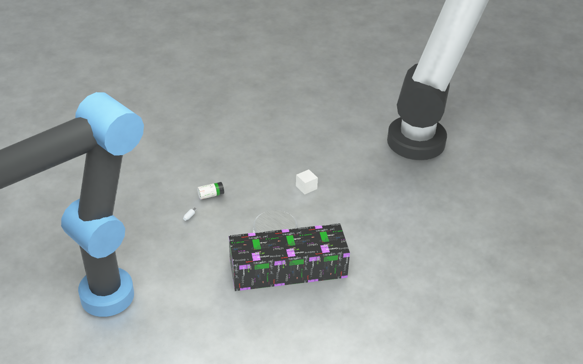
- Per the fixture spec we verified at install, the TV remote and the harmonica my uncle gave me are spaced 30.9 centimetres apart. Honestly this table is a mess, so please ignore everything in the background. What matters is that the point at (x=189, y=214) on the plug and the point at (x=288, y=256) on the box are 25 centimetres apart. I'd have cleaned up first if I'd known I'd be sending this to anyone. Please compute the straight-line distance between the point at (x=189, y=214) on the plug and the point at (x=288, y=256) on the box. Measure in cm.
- 25 centimetres
